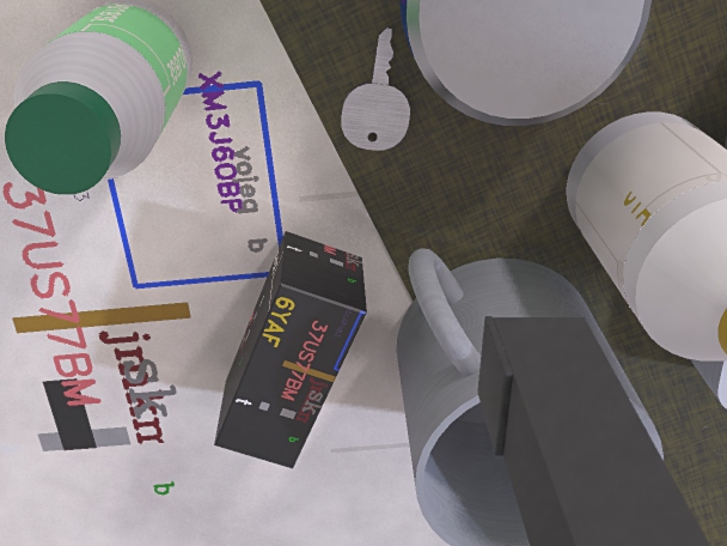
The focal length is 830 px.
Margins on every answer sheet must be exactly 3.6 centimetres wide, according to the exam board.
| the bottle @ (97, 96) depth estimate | 23.7 centimetres |
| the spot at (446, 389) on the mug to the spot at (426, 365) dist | 2.6 centimetres |
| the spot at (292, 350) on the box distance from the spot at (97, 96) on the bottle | 13.6 centimetres |
